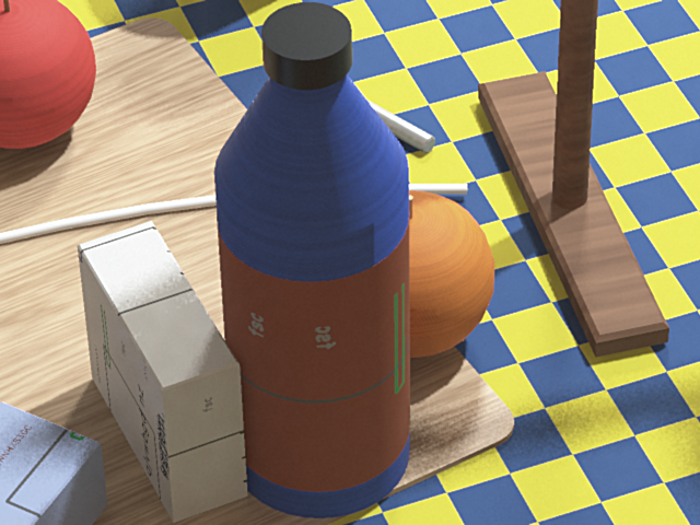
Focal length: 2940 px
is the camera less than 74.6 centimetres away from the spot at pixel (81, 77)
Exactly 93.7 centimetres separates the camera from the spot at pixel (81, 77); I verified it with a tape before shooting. No
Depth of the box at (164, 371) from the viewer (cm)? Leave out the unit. 80.7
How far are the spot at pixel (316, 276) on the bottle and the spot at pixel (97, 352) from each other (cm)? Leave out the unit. 11.3
